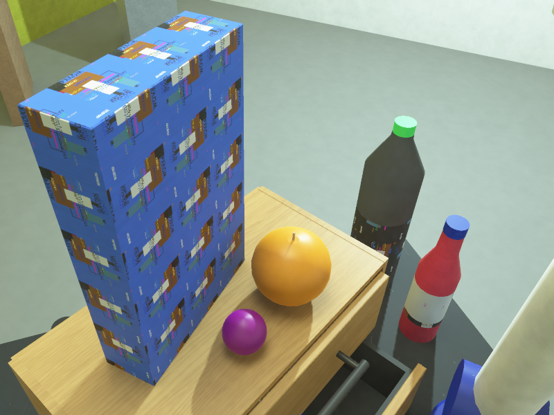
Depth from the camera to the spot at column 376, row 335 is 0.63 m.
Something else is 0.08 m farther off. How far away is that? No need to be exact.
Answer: That would be 0.71 m.
